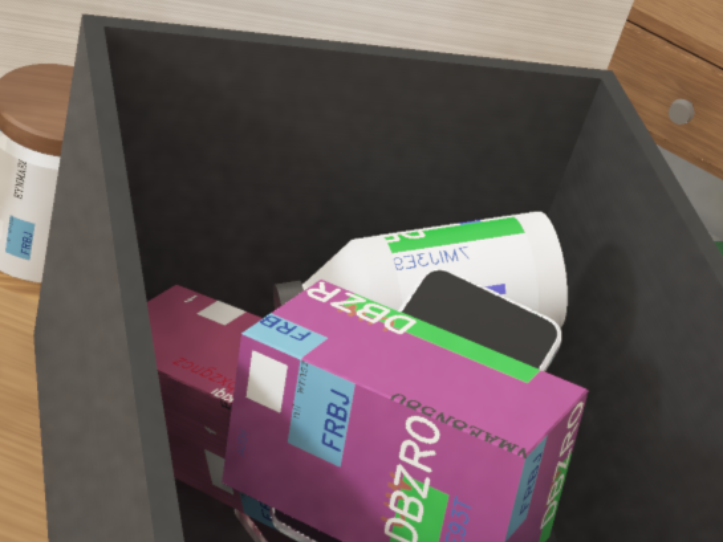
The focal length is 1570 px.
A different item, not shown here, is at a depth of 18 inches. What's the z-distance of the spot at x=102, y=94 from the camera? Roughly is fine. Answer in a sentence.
Seen from the camera, the spot at x=102, y=94 lies at a depth of 30 inches.
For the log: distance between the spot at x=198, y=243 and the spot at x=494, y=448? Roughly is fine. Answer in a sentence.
A straight line from the spot at x=198, y=243 to the spot at x=494, y=448 would be 13 inches long.
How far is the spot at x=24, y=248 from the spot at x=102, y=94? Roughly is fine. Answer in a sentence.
The vector from the spot at x=24, y=248 to the spot at x=102, y=94 has a length of 9 inches.
